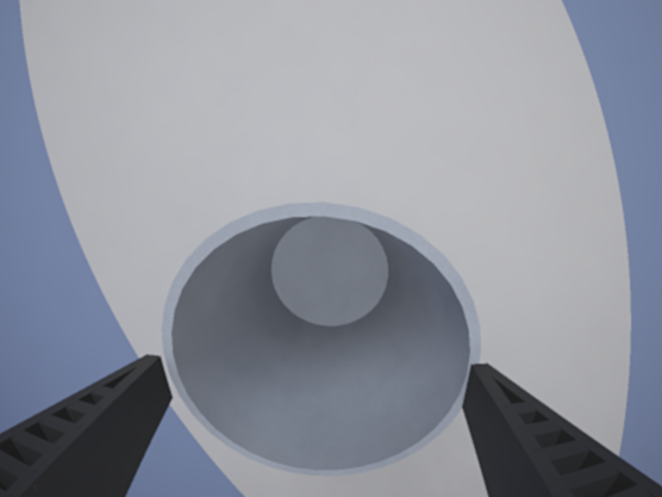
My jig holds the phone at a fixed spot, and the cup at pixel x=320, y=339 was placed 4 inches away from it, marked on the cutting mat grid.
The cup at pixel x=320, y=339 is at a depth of 4 inches.
